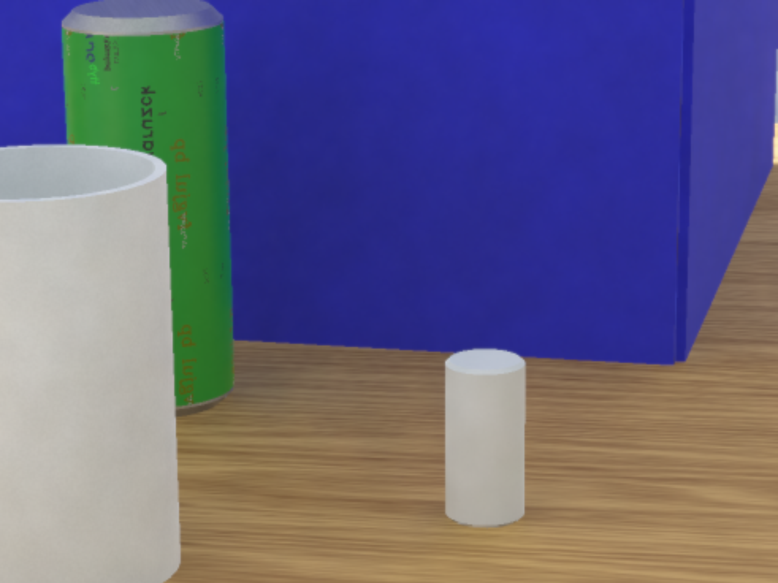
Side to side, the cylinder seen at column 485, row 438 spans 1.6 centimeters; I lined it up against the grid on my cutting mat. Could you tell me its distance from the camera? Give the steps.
Physical size ≈ 1.6 cm, as given
Edge pixels: (446, 438), (523, 438)
Size in the image = 523 - 446 = 77 px
Focal length ≈ 2480 px
Distance from the camera = focal length × physical size / size in the image = 2480 × 1.6 / 77 = 51.5 cm
